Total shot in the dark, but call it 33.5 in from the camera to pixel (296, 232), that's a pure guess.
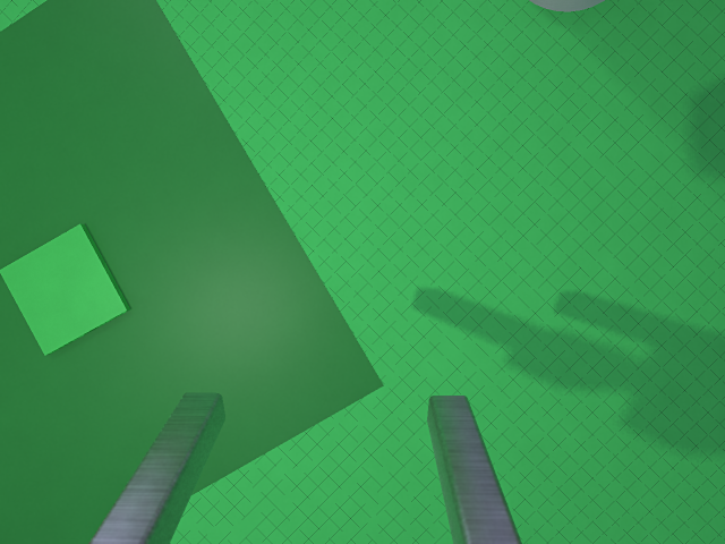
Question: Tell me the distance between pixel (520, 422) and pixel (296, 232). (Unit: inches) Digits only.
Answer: 8

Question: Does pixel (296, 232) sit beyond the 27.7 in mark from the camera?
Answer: No.

